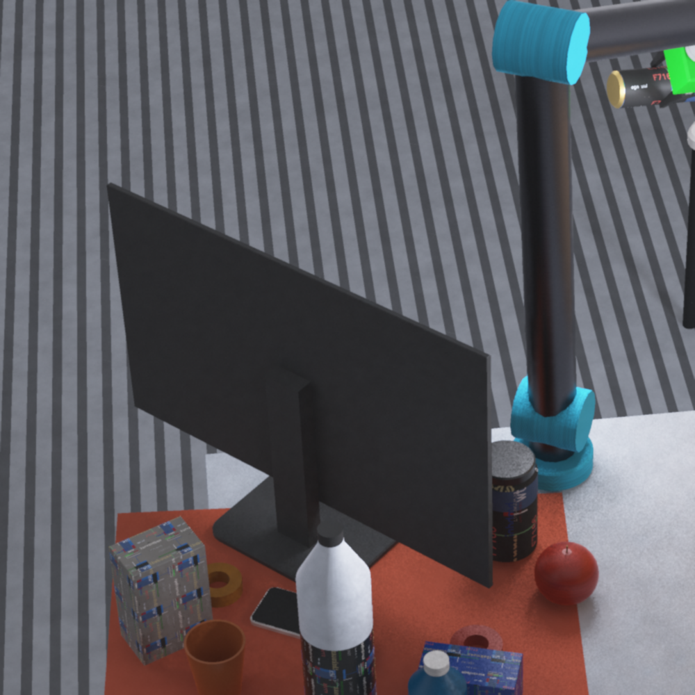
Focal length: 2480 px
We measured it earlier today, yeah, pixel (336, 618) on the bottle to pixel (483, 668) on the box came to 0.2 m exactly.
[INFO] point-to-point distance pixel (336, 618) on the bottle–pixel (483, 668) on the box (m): 0.2
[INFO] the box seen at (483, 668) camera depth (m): 2.7
